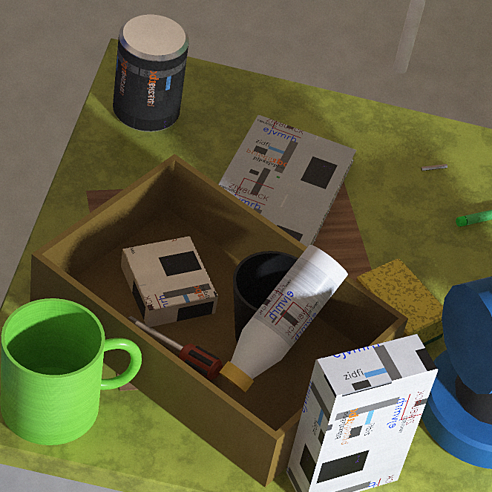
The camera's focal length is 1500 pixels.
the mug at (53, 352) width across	0.4 ft
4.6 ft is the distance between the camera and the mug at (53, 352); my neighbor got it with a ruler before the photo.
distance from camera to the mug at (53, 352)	4.6 ft
